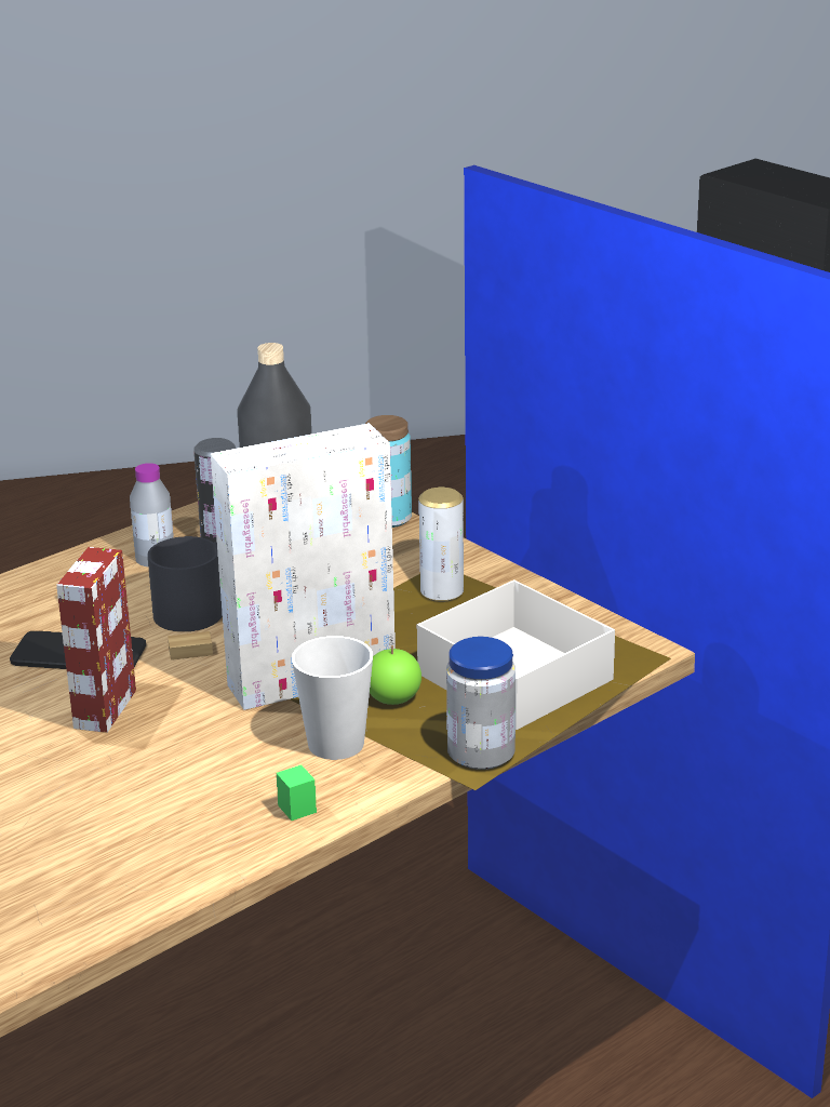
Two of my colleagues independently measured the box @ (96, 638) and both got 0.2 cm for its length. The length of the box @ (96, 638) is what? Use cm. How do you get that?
0.2 cm can't be right, so I'll go by the picture.
Distance from the camera ~ 209.8 cm
Opposite edges: (87, 548), (105, 732)
Apparent span = sqrt((105 - 87)**2 + (732 - 548)**2) = 185 px
Focal length ~ 1930 px
Actual span = distance from the camera * apparent span / focal length = 209.8 * 185 / 1930 = 20.1 cm
